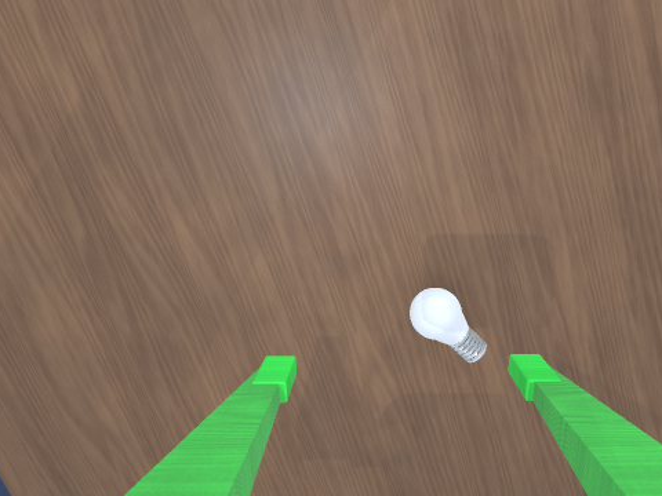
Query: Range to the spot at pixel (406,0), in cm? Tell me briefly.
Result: Roughly 17.2 cm from the viewpoint.
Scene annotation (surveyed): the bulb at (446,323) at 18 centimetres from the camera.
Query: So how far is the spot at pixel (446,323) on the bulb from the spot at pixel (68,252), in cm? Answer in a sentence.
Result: It comes to 20 cm.
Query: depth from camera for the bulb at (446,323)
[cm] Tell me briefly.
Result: Based on your figure, 18 cm.
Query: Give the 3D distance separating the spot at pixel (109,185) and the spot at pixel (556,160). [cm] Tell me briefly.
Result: 22.7 cm
